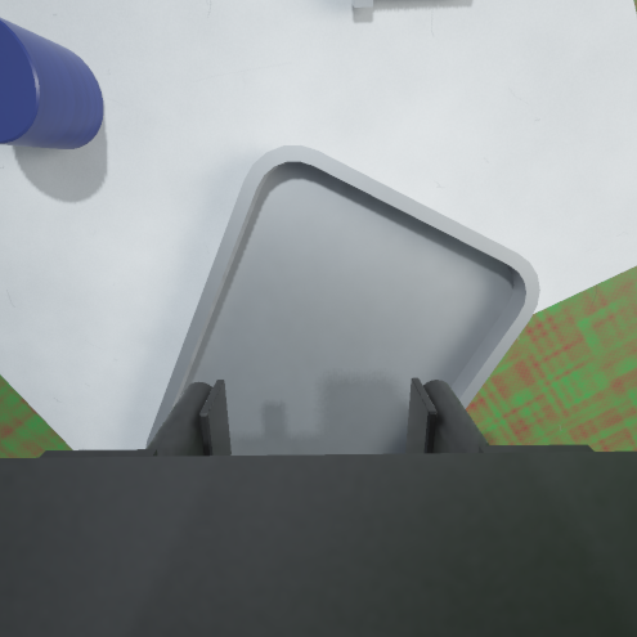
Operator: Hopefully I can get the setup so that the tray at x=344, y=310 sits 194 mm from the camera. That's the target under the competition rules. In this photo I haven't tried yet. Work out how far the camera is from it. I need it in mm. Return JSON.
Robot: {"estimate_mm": 189}
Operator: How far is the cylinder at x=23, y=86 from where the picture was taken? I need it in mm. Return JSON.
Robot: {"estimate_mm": 127}
